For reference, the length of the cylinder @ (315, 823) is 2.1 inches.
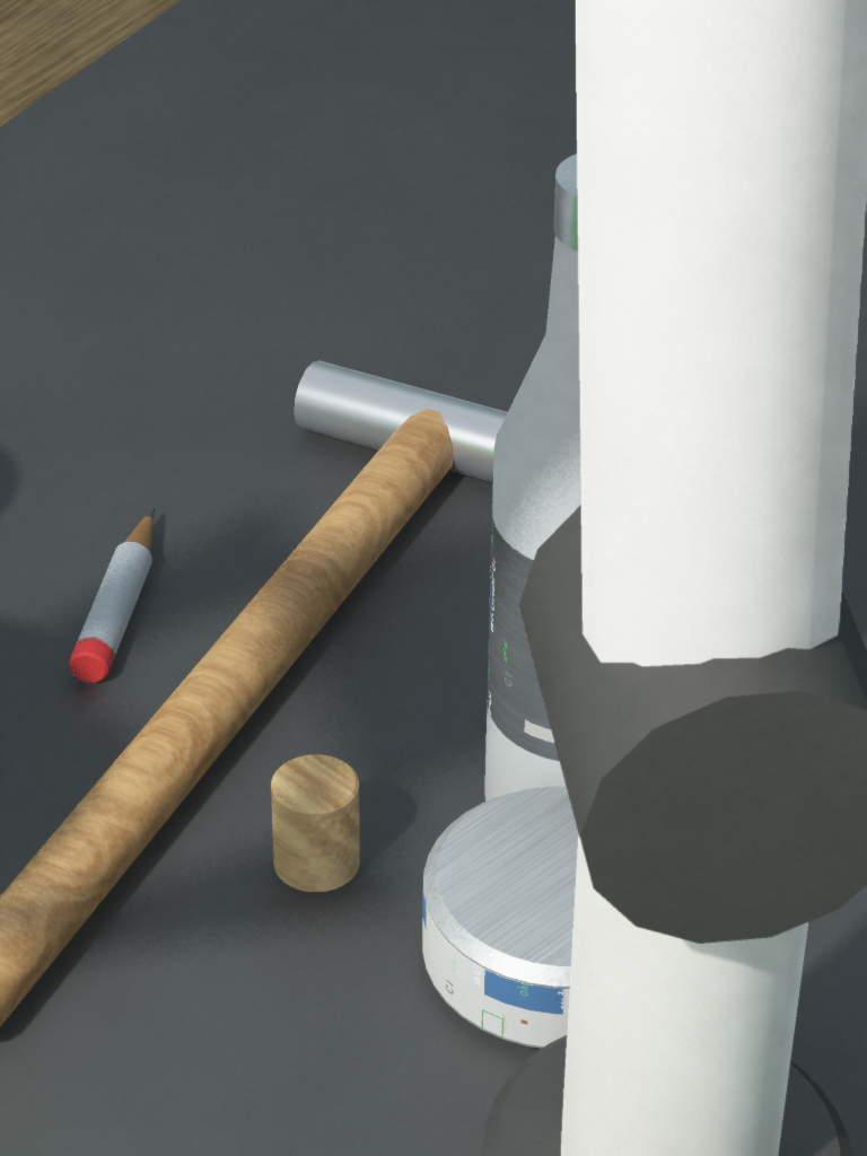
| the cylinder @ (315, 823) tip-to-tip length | 2.1 inches. |
